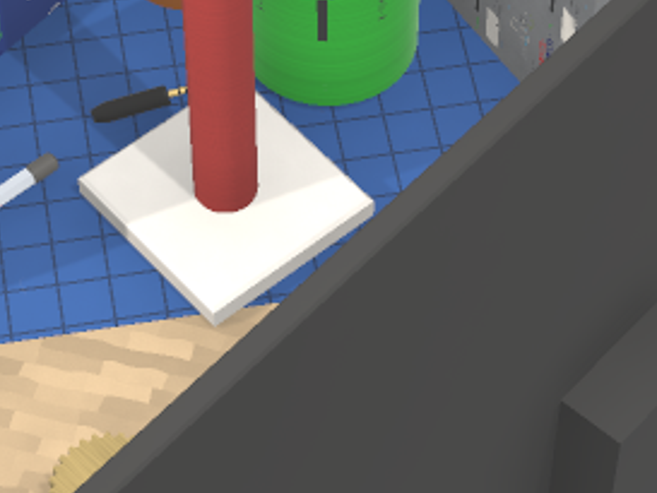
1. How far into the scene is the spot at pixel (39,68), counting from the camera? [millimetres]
1330
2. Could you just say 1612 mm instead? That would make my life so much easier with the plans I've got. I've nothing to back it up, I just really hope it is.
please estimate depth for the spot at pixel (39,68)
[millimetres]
1330
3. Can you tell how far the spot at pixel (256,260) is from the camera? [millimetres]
1248
